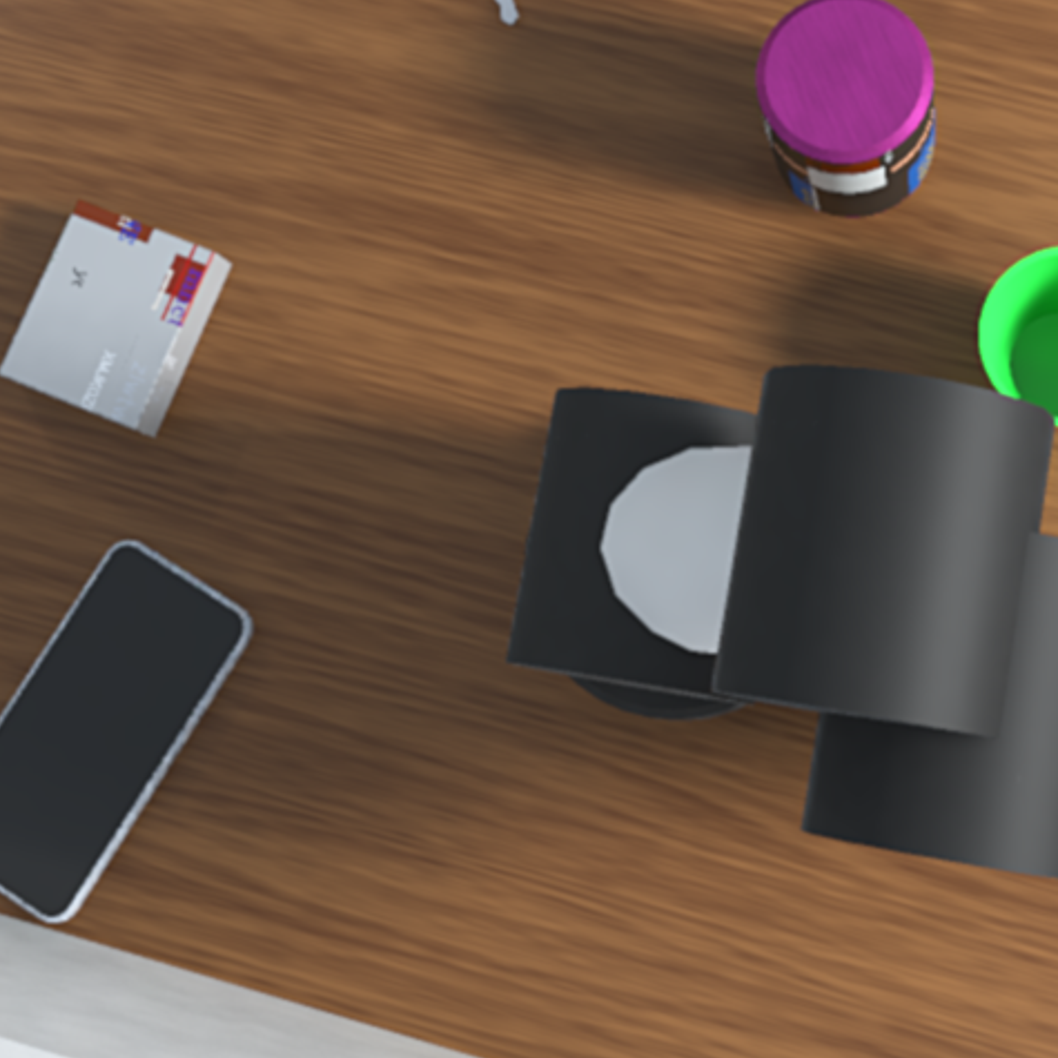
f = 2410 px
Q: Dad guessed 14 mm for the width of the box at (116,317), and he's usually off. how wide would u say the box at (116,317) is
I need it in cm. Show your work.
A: Depth ≈ 109.0 cm
Endpoints: (40, 283), (193, 351)
Size in the image = √((193 - 40)² + (351 - 283)²) = 167 px
Physical size = depth · size in the image / focal length = 109.0 · 167 / 2410 = 7.6 cm
